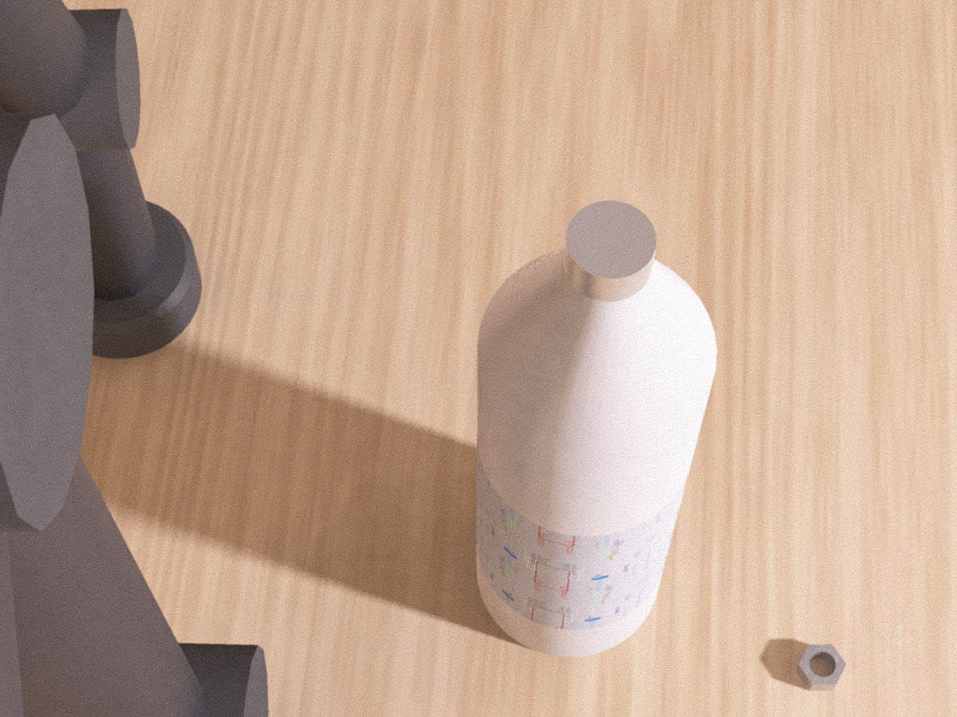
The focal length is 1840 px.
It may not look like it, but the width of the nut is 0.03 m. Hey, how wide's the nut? 0.03 m.
